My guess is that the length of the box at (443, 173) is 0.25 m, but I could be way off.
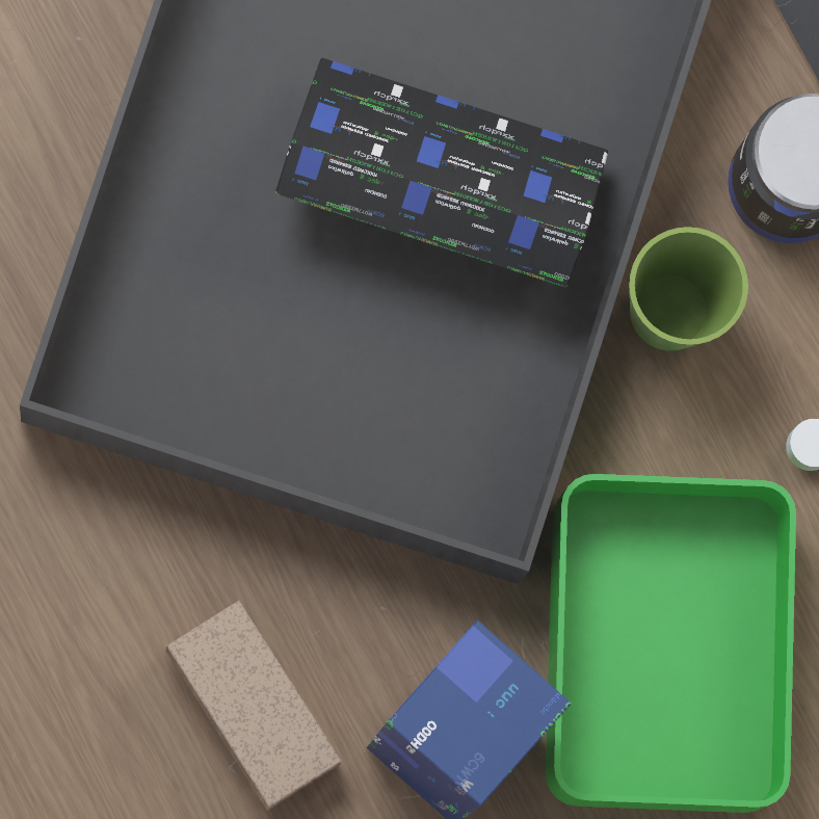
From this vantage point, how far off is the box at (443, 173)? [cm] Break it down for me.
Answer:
Physical size ~ 17.3 cm
Endpoints: (297, 125), (590, 219)
Size in the image = sqrt((590 - 297)**2 + (219 - 125)**2) = 308 px
Focal length ~ 5350 px
Depth = focal length * physical size / size in the image = 5350 * 17.3 / 308 = 300.5 cm
